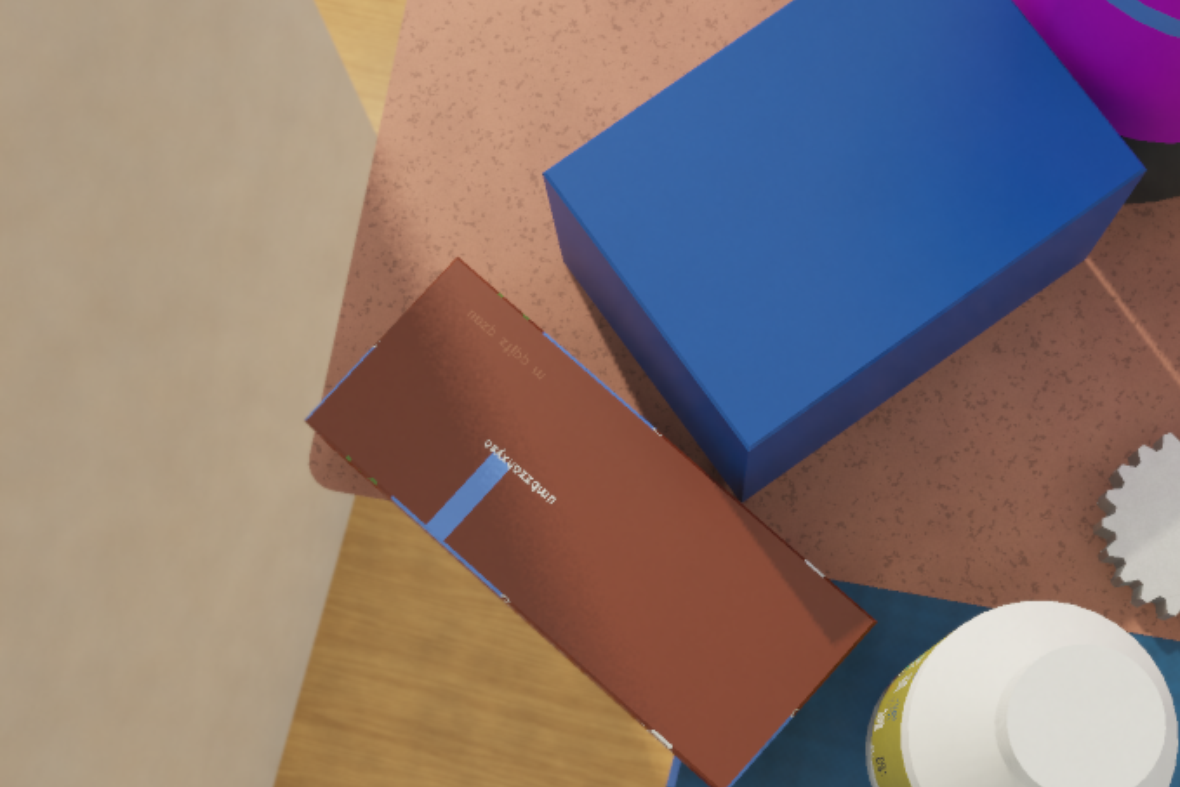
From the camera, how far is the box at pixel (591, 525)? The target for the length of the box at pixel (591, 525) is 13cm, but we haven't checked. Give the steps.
Physical size: about 14.4 cm
Edges: (381, 338), (798, 708)
Size in the image = sqrt((798 - 381)^2 + (708 - 338)^2) = 557 px
Focal length: about 1590 px
Distance = focal length * physical size / size in the image = 1590 * 14.4 / 557 = 41.1 cm
